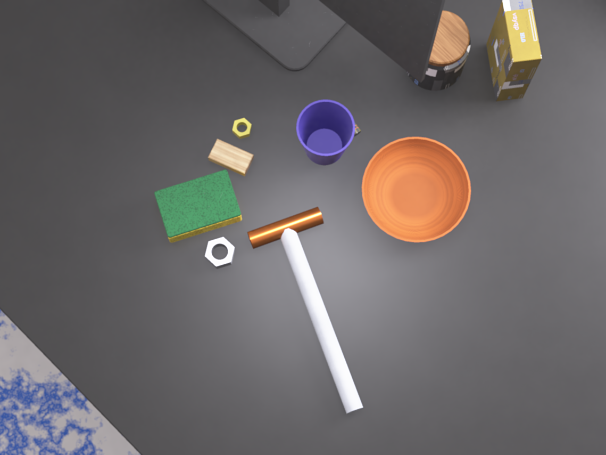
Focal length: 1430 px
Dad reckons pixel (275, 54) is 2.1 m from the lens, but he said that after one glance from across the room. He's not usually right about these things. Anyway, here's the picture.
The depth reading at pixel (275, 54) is 2.16 m.
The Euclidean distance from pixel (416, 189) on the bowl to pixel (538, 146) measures 0.2 m.
